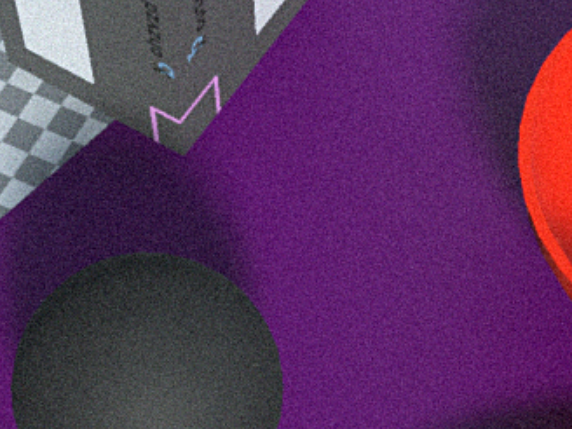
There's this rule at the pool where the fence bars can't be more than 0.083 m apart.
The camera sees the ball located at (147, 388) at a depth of 0.46 m.
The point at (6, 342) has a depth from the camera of 0.538 m.
